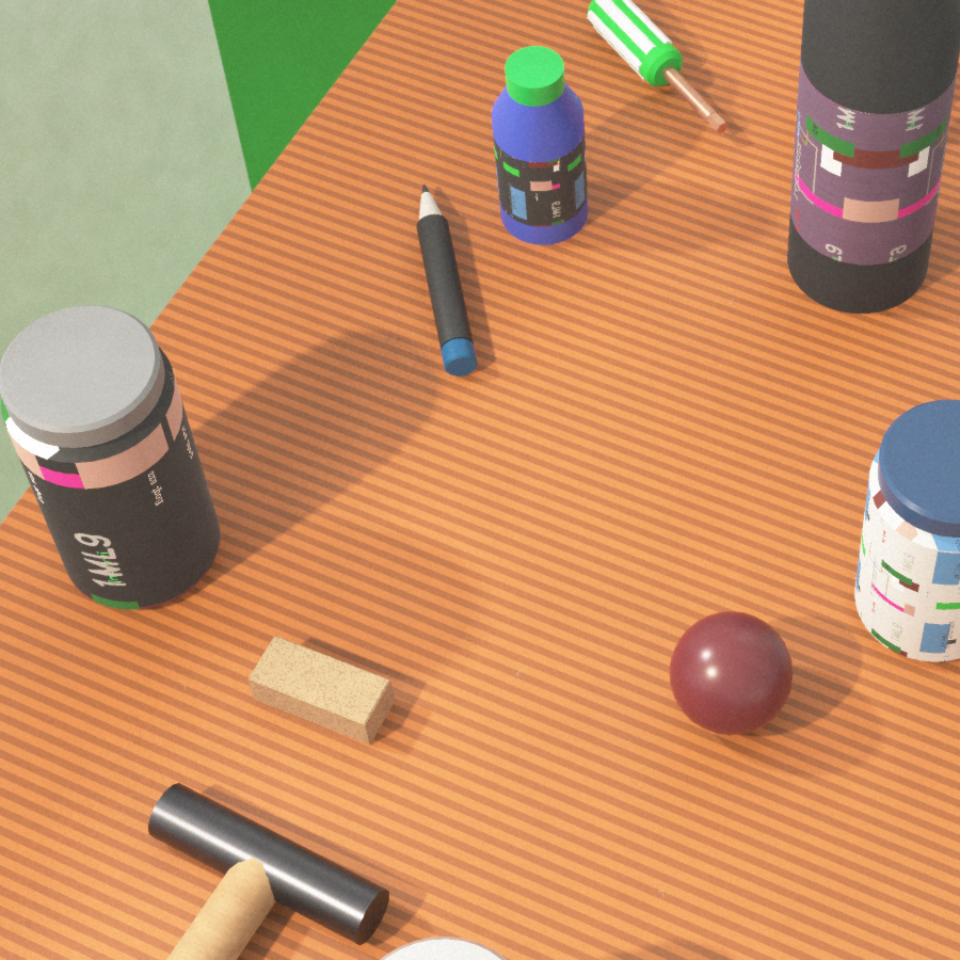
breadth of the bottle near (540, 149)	0.047 m
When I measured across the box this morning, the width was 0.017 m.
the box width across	0.017 m
